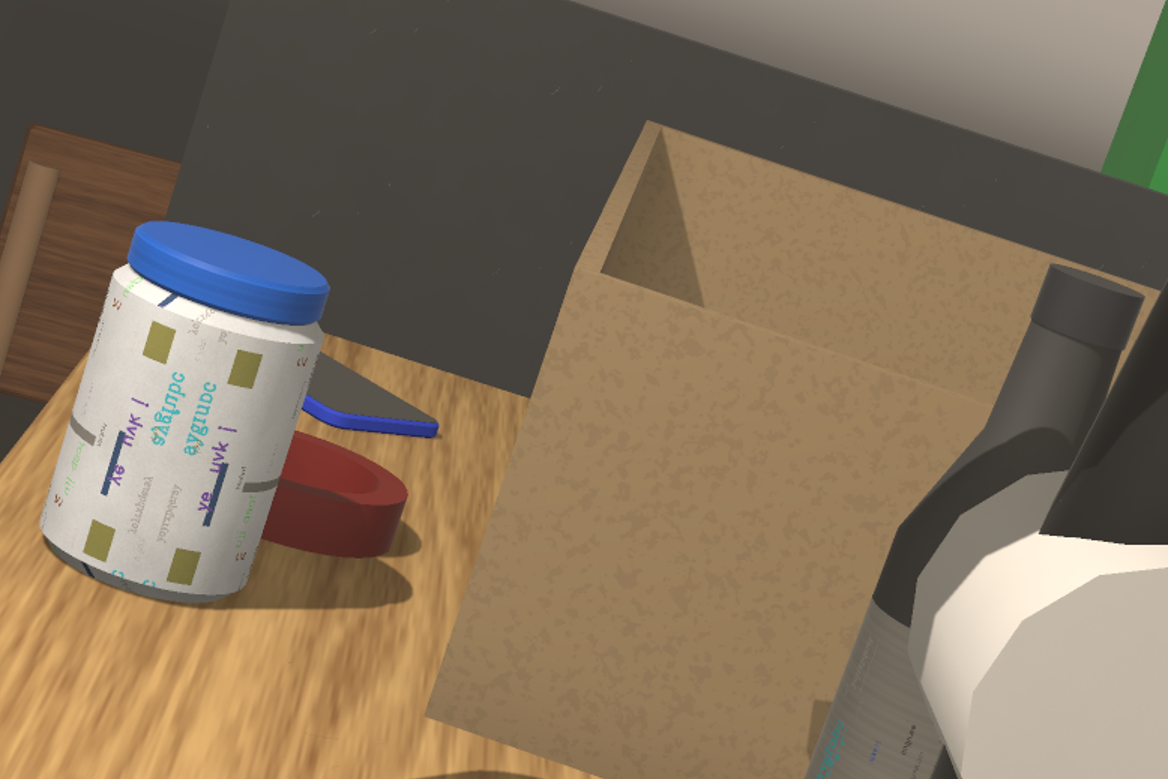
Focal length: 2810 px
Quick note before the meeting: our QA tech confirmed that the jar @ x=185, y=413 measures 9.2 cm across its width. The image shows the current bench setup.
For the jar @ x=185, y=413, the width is 9.2 cm.
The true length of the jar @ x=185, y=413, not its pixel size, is 16 cm.
